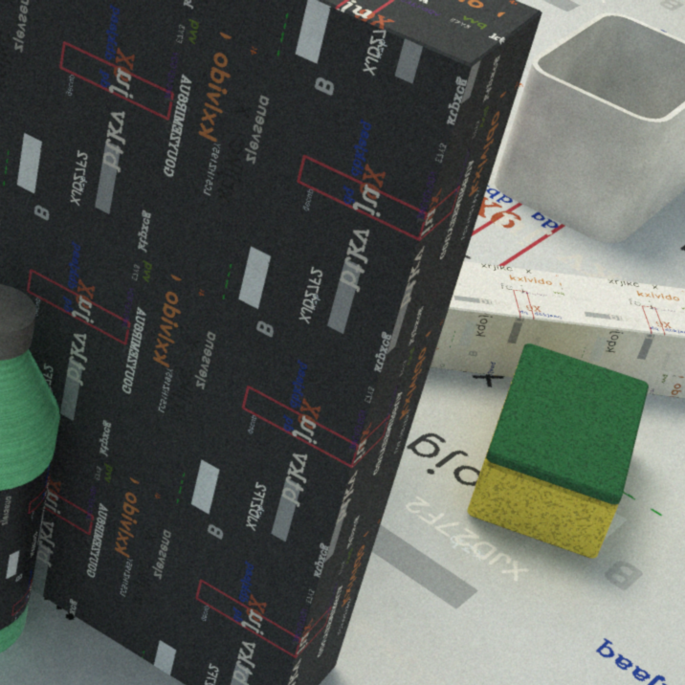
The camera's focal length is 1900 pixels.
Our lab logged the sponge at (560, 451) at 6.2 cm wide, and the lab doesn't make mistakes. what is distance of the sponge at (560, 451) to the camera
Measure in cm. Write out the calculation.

Actual size = 6.2 cm (given)
Endpoints: (496, 428), (627, 473)
Size in pixels = √((627 − 496)² + (473 − 428)²) = 139 px
Depth = focal length × actual size / size in pixels = 1900 × 6.2 / 139 = 84.7 cm
